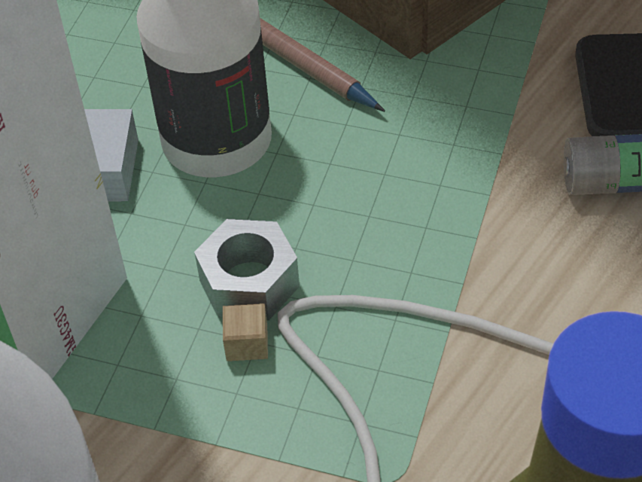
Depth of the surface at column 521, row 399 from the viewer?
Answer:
53.6 cm.
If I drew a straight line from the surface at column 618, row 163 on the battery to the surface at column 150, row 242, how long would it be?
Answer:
roughly 21.2 cm
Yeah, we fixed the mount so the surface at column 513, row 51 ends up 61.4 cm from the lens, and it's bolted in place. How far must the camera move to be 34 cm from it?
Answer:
It works out to 27.4 cm.
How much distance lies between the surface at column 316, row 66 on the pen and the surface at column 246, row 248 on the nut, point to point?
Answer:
It comes to 10.9 cm.
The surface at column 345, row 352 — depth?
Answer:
51 cm.
